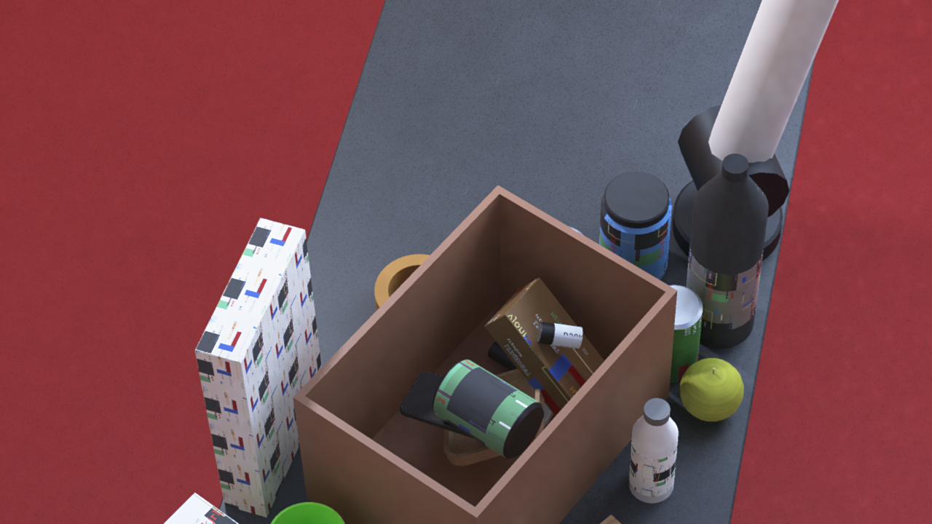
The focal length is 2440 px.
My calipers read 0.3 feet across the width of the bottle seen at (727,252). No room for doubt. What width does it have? 0.3 feet
